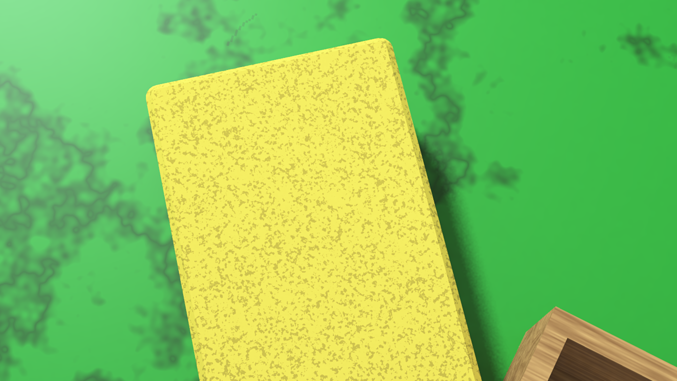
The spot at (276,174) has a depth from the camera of 276 mm.
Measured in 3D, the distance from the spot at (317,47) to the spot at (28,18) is 94 mm.
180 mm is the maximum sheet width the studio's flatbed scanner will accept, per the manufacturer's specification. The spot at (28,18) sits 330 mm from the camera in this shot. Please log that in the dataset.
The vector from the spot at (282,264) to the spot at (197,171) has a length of 34 mm.
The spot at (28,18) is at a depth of 330 mm.
